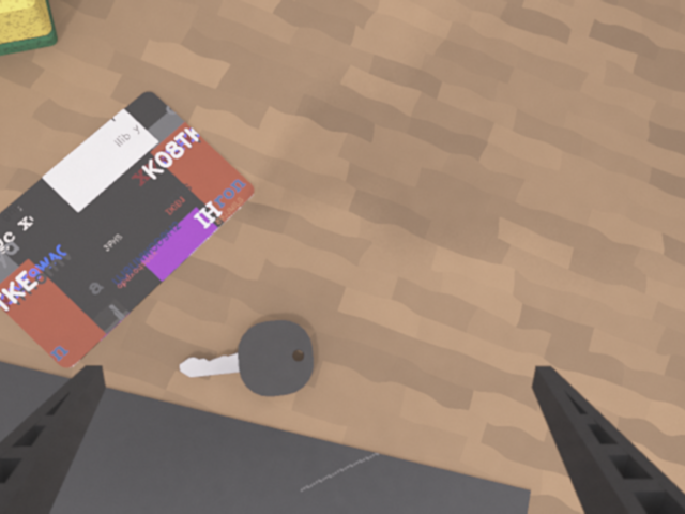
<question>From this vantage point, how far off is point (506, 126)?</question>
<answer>Roughly 23.4 centimeters from the viewpoint.</answer>
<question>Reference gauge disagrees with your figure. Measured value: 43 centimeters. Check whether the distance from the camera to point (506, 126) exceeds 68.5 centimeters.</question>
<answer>no</answer>
